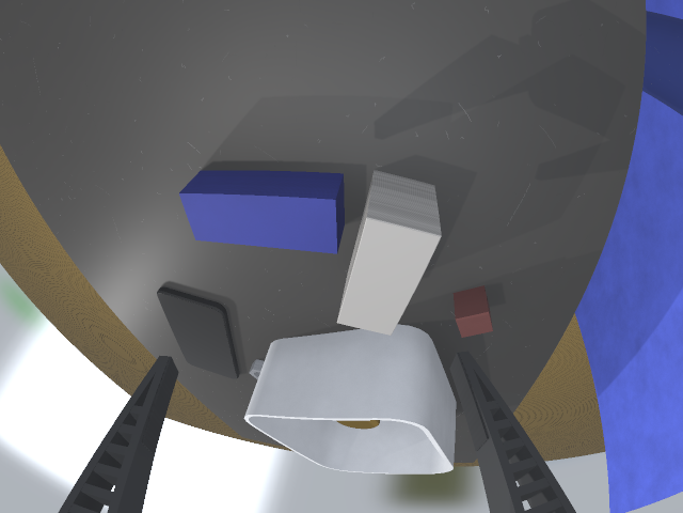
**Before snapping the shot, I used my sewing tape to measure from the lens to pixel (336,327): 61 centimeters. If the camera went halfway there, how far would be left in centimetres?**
30.5

